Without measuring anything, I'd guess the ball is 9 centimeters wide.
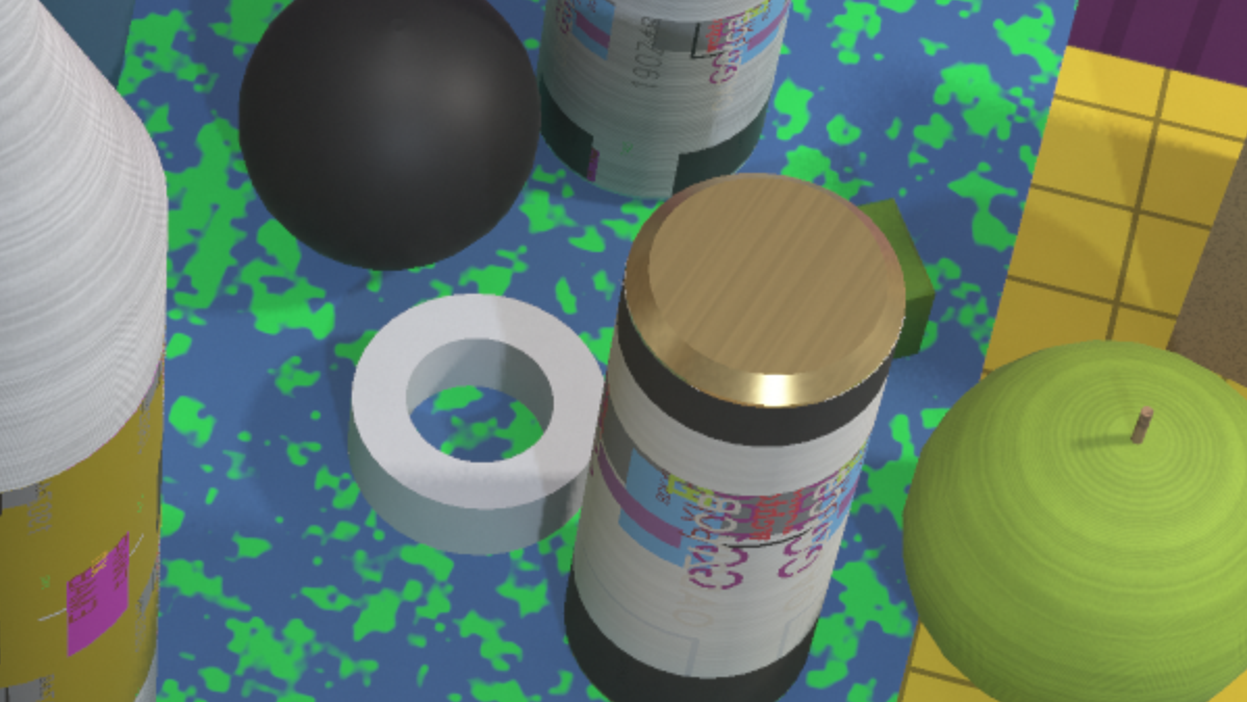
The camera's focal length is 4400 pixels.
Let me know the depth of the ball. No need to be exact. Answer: 94 centimeters
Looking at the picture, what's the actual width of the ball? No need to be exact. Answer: 6 centimeters
